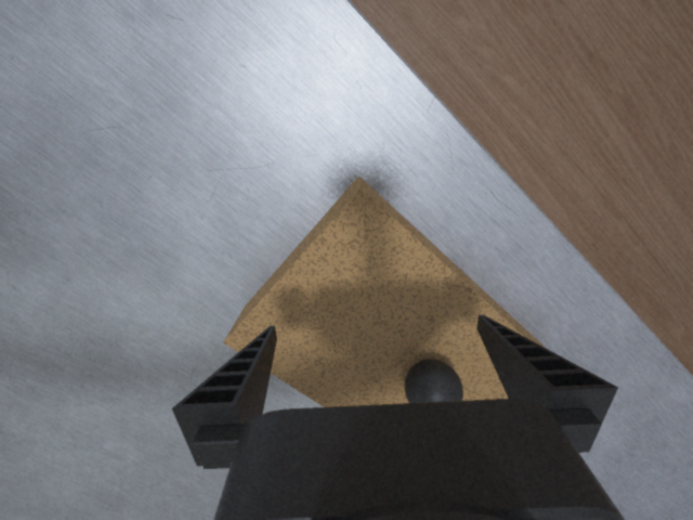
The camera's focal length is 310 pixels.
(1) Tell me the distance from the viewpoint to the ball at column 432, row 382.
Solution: Around 201 mm.
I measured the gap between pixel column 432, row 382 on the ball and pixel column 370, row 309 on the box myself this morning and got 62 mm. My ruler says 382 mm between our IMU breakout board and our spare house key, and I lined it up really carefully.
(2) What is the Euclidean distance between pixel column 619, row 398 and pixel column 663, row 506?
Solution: Around 214 mm.
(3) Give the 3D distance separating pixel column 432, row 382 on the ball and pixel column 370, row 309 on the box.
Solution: 62 mm.
